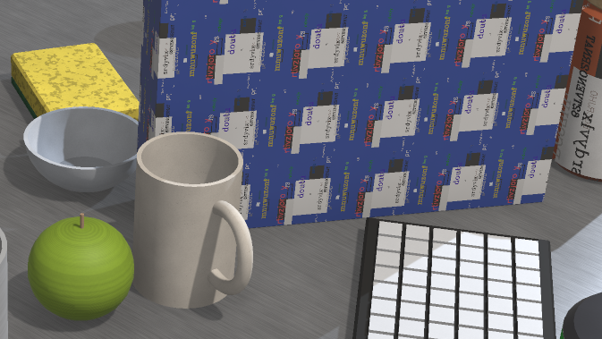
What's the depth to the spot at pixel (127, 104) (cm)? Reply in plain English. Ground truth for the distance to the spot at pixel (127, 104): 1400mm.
The depth is 140 centimetres.
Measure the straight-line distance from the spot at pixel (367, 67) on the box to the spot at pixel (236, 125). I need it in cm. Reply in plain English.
I get 11 centimetres.
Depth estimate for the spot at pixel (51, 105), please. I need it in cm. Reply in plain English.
The camera is 138.7 centimetres from the spot at pixel (51, 105).
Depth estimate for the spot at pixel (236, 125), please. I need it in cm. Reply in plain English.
It's 125 centimetres away.
